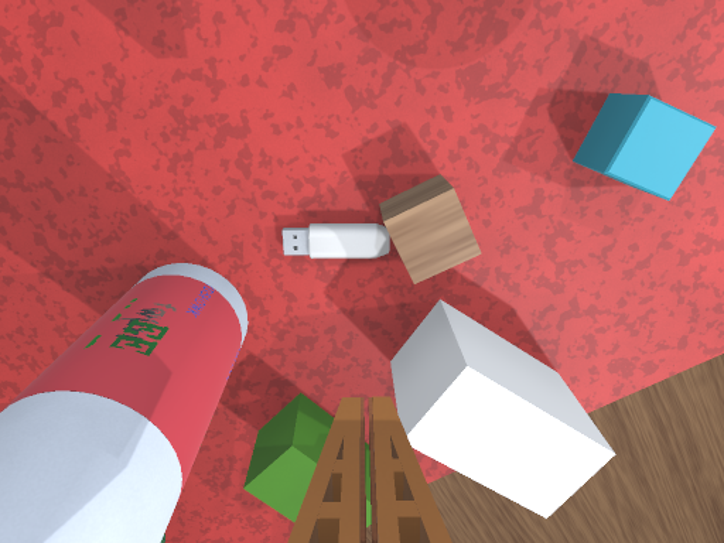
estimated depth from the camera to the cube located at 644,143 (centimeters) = 18.2
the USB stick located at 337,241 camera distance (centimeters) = 21.5
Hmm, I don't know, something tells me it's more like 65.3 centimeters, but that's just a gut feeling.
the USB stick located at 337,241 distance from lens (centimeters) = 21.5
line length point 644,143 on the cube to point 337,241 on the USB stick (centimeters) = 12.8
